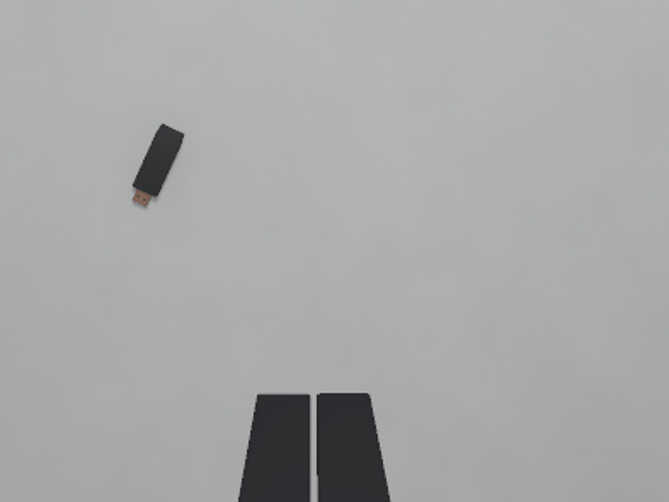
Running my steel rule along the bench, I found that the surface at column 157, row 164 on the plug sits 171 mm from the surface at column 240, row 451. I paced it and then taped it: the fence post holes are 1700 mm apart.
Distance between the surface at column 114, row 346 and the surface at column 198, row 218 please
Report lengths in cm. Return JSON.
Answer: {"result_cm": 8.6}
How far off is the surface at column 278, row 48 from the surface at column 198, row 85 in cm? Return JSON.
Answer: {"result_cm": 4.6}
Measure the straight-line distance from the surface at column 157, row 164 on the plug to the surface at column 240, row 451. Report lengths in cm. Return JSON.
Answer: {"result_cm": 17.1}
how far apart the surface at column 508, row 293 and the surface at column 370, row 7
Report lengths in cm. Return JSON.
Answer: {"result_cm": 17.5}
